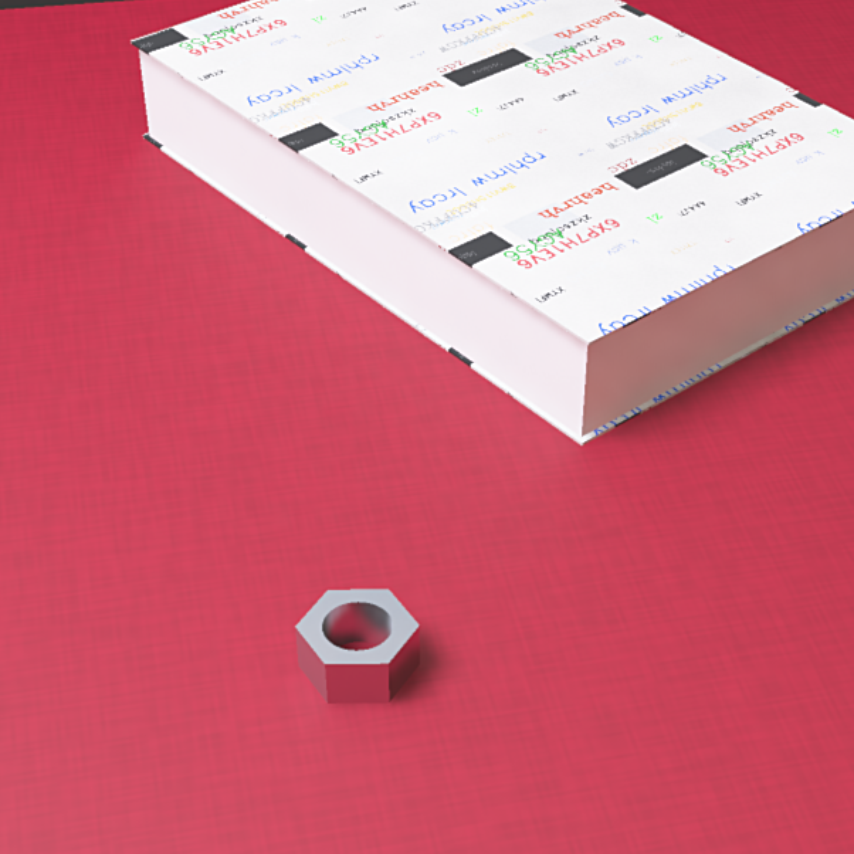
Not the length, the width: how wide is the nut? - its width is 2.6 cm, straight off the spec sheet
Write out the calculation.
True span = 2.6 cm (from the question)
So the width is 2.6 cm.
